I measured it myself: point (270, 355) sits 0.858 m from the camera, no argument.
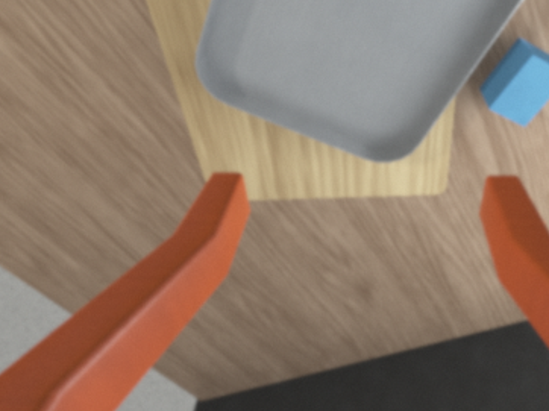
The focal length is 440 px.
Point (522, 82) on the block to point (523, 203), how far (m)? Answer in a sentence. In the real scene, point (522, 82) on the block and point (523, 203) are separated by 0.342 m, point to point.
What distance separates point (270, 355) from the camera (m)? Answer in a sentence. The depth at point (270, 355) is 0.858 m.
